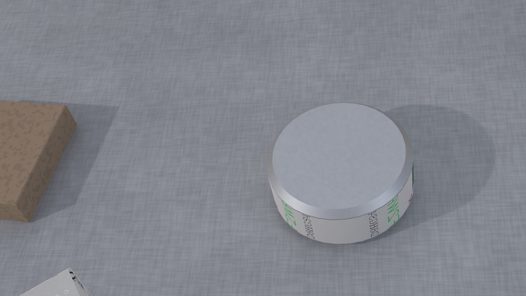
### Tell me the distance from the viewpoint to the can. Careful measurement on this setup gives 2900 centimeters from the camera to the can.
Roughly 42.6 centimeters. The 2900 centimeters figure must have the wrong number or unit.

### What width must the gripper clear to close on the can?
8.2 centimeters

